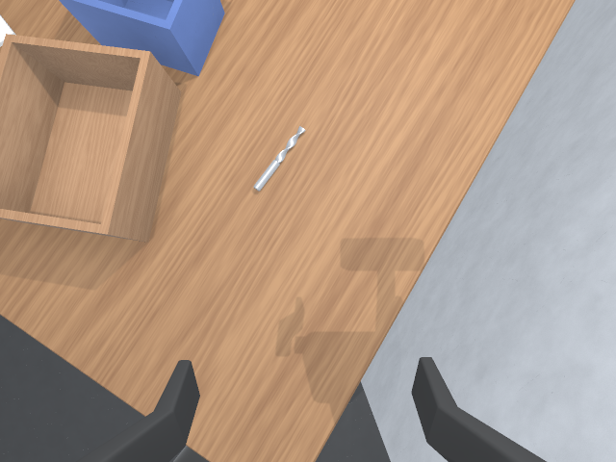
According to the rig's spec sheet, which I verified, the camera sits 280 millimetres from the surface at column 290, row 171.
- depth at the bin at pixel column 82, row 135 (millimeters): 289
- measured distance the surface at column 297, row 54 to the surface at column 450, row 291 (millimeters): 496
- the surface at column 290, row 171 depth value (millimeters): 280
